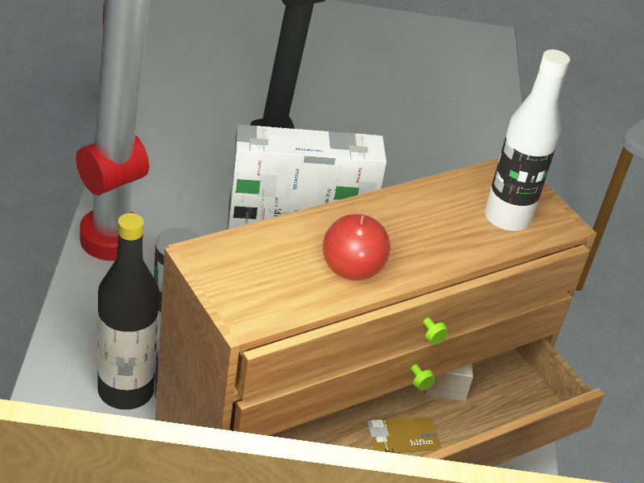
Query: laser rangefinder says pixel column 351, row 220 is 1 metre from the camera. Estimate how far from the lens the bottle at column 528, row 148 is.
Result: 1.04 metres.
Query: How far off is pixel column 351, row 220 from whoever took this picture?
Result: 1 metre.
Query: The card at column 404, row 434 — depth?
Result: 1.13 metres.
